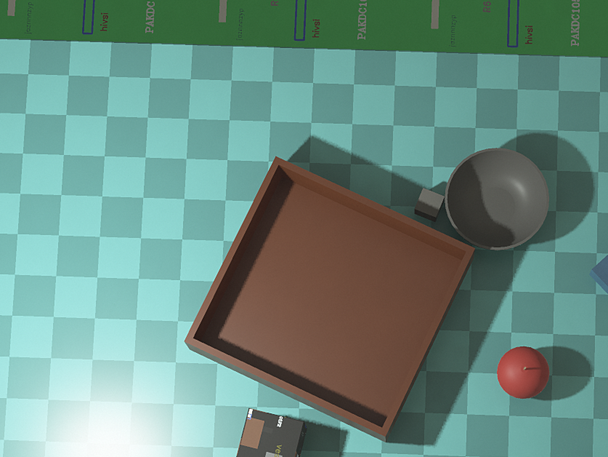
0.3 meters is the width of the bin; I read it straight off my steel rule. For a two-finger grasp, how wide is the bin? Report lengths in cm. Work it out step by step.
True size = 30.0 cm (from the question)
There's nothing to calculate: the width is 30.0 cm.
